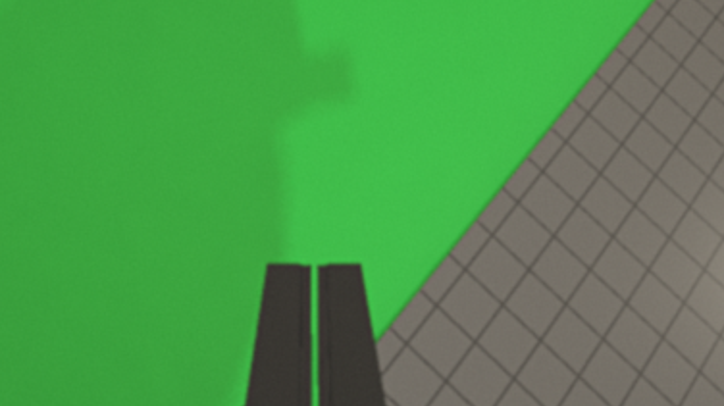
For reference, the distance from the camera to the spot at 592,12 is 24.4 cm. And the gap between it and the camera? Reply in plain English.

The depth is 24.4 cm.

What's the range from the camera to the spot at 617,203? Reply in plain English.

The depth is 22.4 cm.

